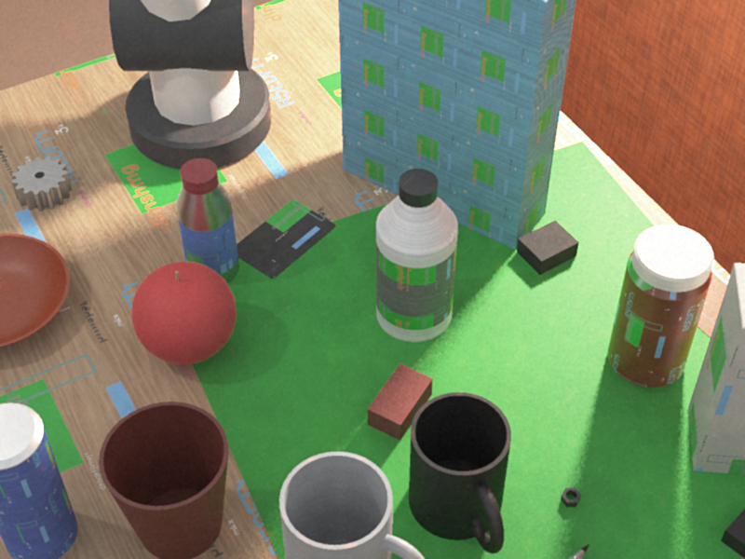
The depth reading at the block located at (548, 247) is 1068 mm.
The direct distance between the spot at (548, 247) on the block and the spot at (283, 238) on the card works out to 237 mm.
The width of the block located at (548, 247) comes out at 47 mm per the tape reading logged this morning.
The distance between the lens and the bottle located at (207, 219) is 1007 mm.
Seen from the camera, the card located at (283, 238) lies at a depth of 1106 mm.
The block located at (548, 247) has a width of 47 mm.
